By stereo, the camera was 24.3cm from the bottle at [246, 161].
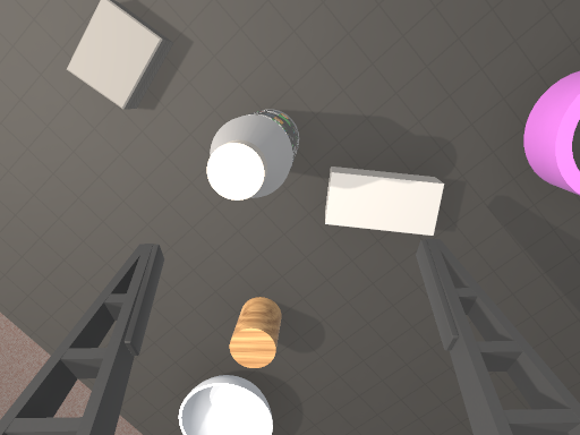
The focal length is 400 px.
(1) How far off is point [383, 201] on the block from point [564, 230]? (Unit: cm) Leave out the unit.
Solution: 20.3
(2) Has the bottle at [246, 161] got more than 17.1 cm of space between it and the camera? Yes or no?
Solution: Yes
